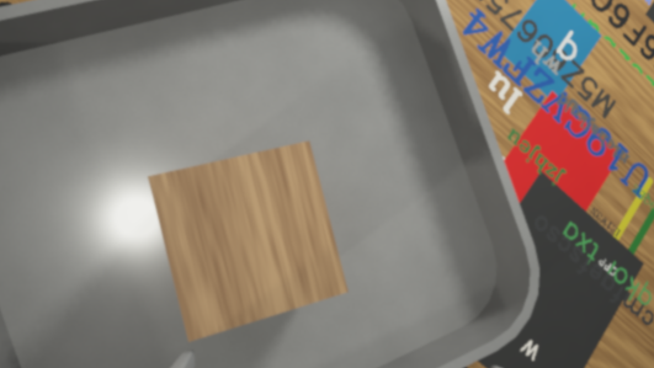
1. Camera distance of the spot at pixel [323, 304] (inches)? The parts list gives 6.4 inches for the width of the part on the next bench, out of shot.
7.4
